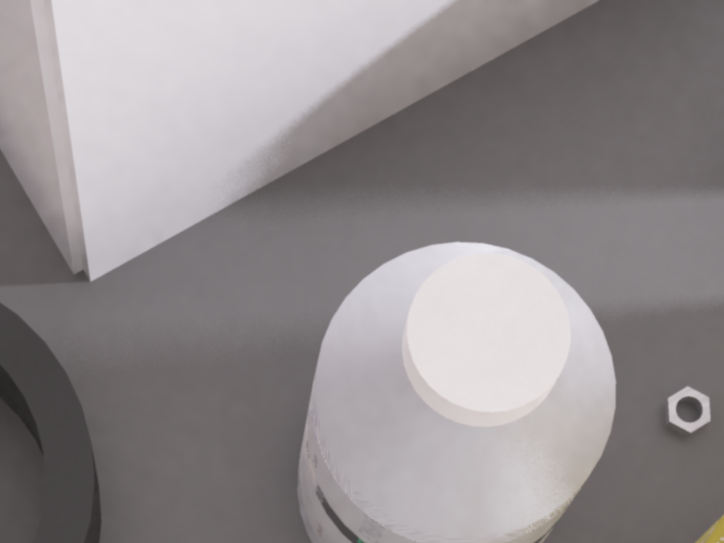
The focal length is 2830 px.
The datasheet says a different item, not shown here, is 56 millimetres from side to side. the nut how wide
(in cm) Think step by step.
Depth ≈ 66.3 cm
Edge pixels: (666, 424), (708, 398)
Size in the image = √((708 − 666)² + (424 − 398)²) = 49 px
Physical size = depth × size in the image / focal length = 66.3 × 49 / 2830 = 1.1 cm
